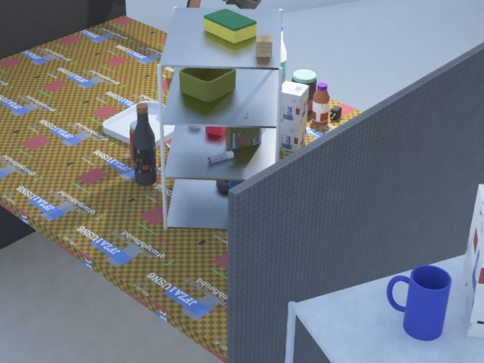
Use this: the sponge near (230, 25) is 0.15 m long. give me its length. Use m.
It's 0.15 m long.
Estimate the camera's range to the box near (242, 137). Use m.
2.46 m.
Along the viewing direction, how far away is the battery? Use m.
It's 2.4 m away.
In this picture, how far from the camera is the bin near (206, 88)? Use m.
2.34 m.
